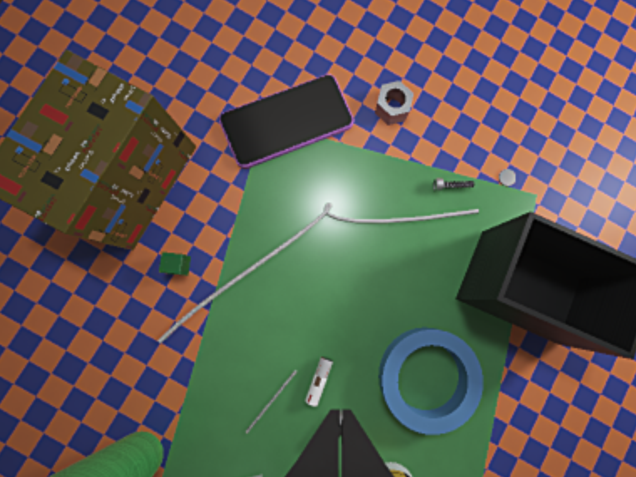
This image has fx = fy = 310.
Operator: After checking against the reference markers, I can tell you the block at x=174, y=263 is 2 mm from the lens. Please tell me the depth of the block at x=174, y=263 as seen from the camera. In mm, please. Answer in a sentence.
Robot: About 341 mm, going by the photo. Is 2 mm a typo?
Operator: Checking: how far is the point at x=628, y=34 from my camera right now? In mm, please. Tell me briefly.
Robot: Estimated at 405 mm.
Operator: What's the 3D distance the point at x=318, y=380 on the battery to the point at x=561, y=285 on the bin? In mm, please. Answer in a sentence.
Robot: They're about 305 mm apart.
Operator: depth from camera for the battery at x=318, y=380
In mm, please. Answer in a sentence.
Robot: The depth is 320 mm.
